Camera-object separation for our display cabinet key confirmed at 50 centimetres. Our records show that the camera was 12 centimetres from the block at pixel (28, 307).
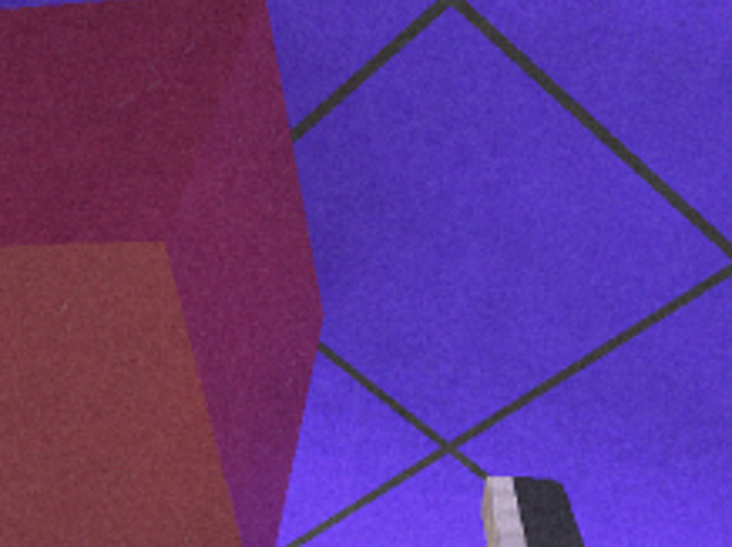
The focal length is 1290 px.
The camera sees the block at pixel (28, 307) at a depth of 12 centimetres.
